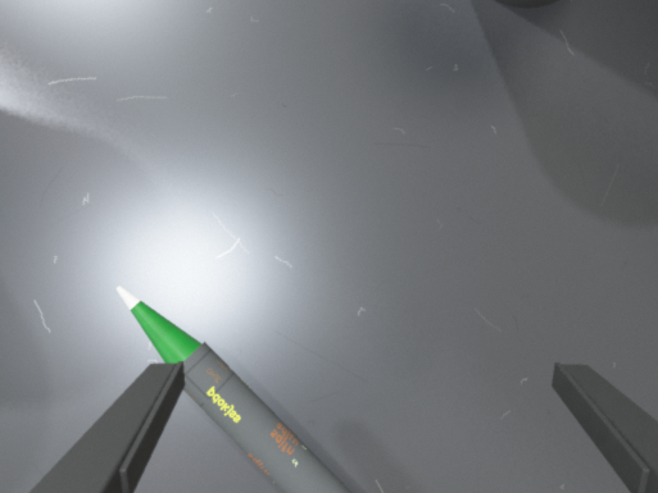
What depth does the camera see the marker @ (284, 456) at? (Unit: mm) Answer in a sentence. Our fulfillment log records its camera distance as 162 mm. The camera is 162 mm from the marker @ (284, 456).
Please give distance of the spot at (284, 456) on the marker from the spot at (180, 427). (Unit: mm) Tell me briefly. 36 mm
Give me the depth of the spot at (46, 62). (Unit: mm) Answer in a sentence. The depth is 178 mm.
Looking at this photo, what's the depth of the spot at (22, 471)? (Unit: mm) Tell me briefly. Depth: 165 mm.
